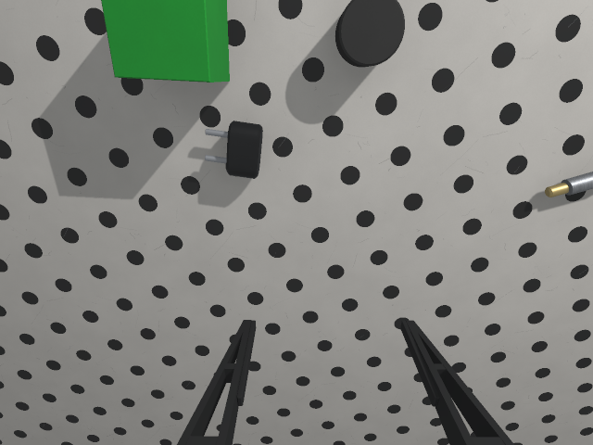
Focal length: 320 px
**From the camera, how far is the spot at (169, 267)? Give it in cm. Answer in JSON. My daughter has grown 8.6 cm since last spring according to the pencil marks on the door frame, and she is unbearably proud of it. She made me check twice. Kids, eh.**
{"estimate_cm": 28.8}

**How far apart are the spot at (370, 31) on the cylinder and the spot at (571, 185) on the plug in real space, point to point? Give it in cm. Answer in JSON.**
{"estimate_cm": 19.2}

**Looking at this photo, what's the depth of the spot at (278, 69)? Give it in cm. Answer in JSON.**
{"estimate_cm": 21.8}

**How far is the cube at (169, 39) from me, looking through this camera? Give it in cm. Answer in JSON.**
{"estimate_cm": 16.5}

